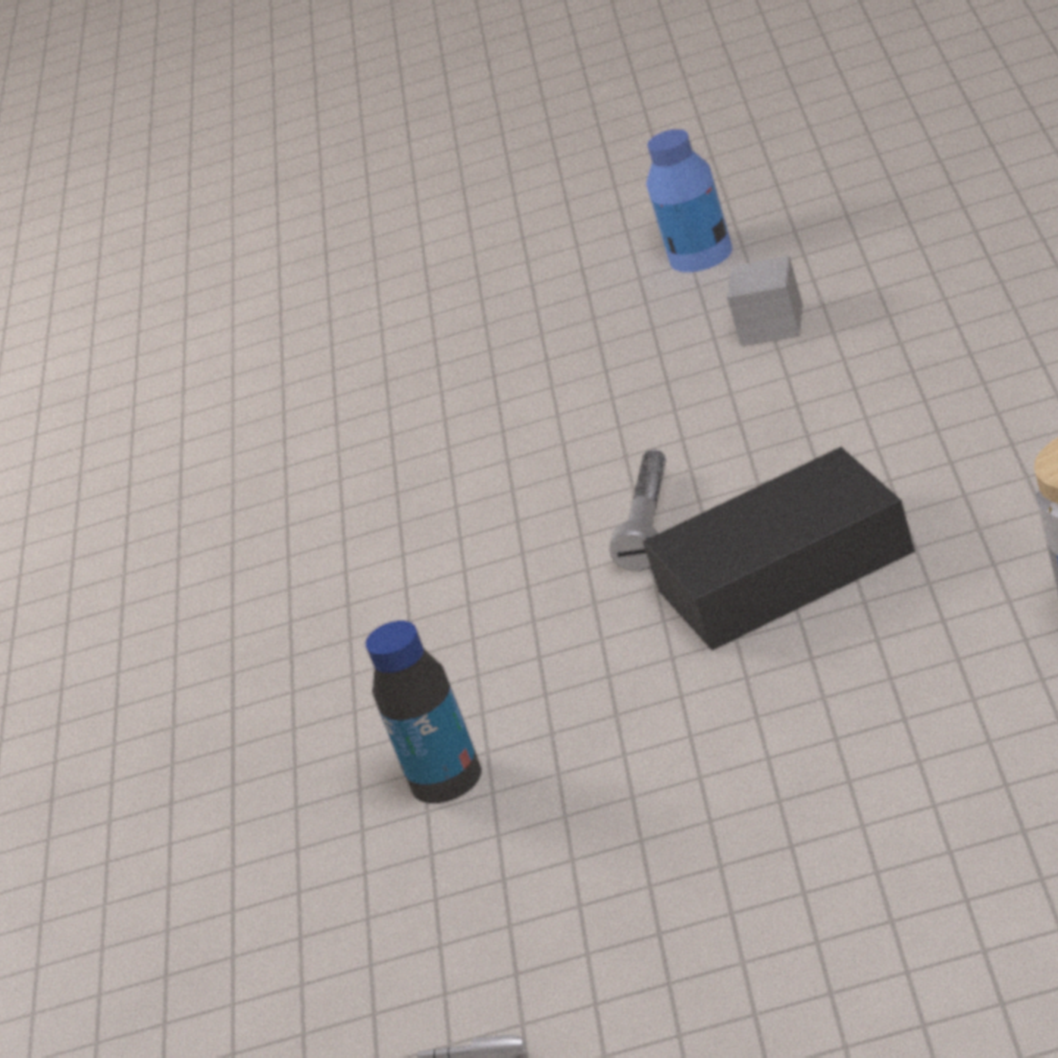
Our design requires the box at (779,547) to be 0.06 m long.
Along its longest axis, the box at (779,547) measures 0.14 m.
